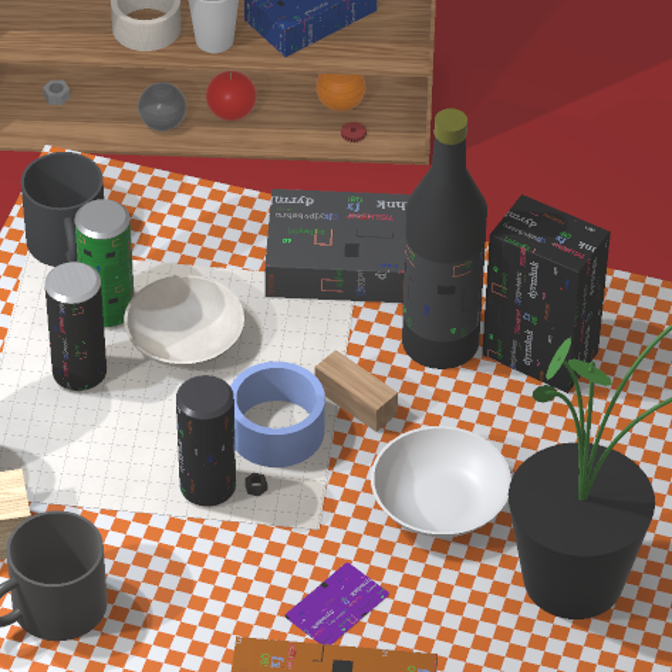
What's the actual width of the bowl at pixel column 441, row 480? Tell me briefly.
roughly 0.13 m
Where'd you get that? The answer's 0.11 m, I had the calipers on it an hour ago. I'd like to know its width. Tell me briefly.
According to the information above, 0.11 m.
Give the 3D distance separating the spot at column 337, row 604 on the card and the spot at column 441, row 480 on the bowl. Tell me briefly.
Straight line: 0.15 m.
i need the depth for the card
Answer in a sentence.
The camera is 2.51 m from the card.
